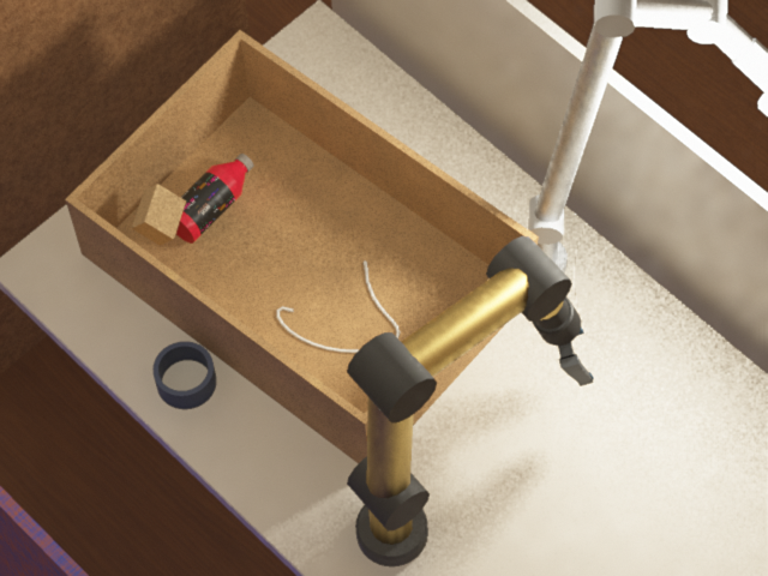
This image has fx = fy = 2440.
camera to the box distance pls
3.76 metres
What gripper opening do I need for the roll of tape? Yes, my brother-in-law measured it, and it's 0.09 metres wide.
0.09 metres
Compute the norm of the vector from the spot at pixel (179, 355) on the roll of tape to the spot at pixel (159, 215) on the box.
0.22 metres
